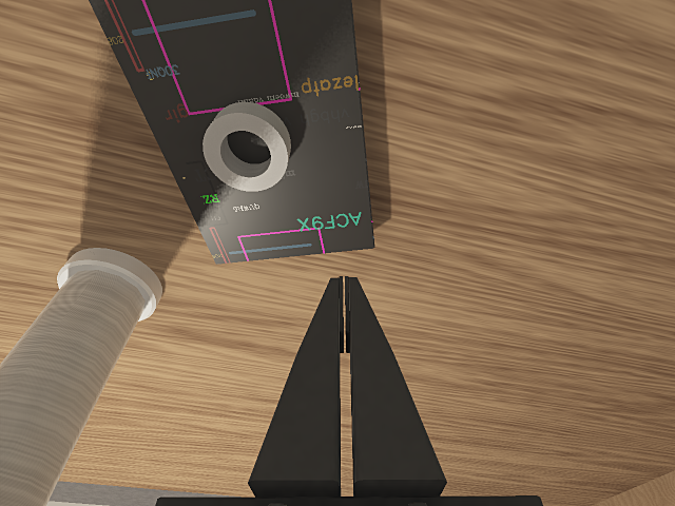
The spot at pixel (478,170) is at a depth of 28.6 cm.
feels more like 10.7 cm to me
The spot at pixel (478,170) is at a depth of 28.6 cm.
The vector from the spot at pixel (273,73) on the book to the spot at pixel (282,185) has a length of 7.6 cm.
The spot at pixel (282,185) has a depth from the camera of 26.8 cm.
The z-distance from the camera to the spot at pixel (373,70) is 23.9 cm.
